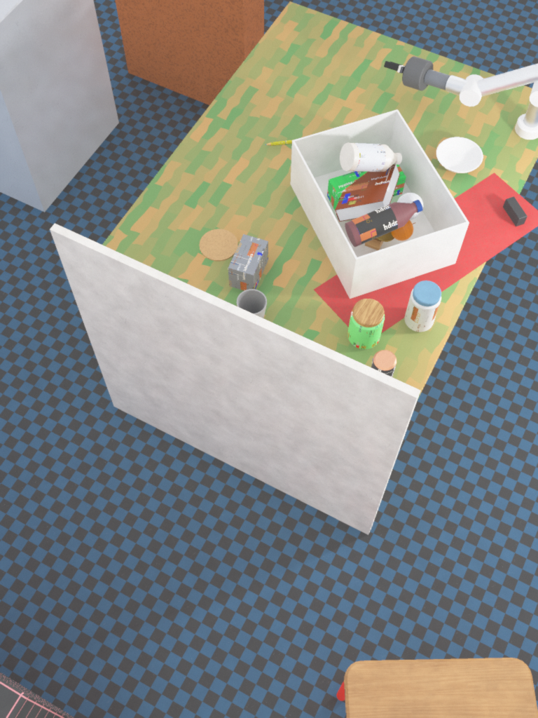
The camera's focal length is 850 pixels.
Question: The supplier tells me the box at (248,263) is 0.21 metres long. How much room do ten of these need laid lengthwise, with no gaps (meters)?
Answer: It works out to 2.1 metres.

